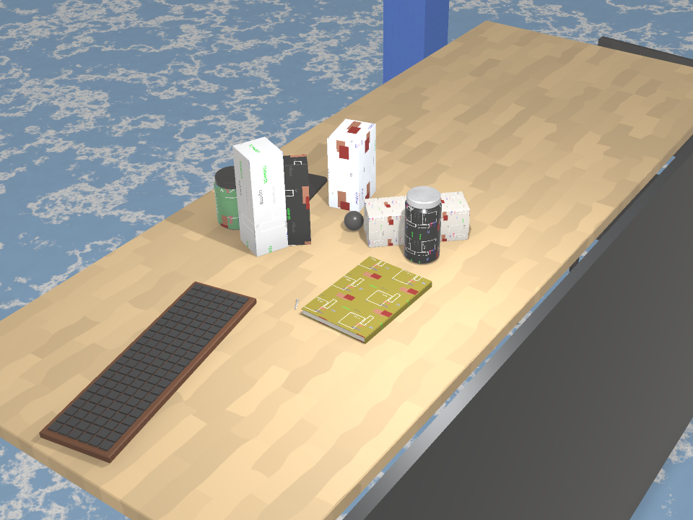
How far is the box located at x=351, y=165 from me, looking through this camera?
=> ~6.5 feet
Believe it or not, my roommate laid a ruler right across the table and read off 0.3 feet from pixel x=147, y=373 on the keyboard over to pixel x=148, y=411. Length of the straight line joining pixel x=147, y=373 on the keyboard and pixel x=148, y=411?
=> 0.3 feet
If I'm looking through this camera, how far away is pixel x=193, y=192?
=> ~13.1 feet
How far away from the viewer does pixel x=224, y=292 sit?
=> ~5.9 feet
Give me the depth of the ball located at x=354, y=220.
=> ~6.5 feet
